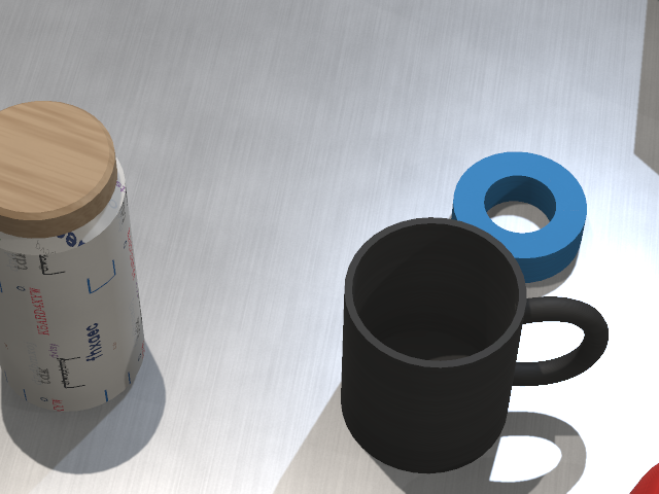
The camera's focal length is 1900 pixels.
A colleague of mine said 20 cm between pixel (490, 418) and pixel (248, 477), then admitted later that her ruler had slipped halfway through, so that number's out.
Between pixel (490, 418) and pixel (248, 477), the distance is 10 cm.
